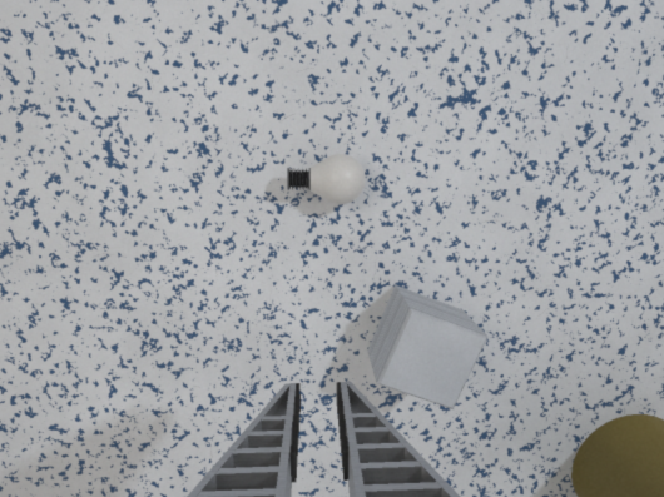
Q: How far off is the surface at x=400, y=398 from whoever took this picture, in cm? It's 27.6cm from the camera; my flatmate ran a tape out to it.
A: 27.6
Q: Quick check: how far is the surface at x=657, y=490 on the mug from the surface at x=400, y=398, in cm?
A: 13.8
